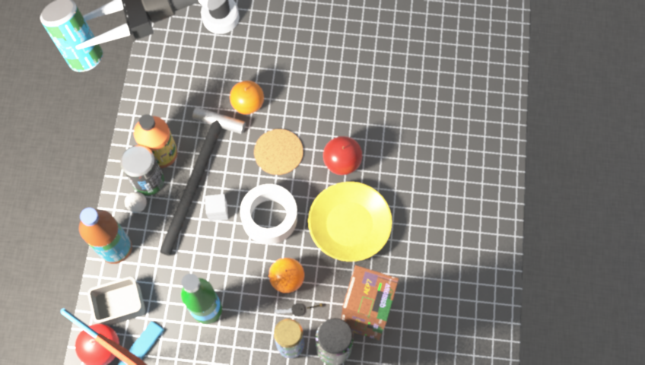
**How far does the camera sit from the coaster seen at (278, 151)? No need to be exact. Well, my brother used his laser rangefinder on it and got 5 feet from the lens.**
5 feet.

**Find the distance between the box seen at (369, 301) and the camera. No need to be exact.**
4 feet.

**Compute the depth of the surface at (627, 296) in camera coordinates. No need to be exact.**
7 feet.

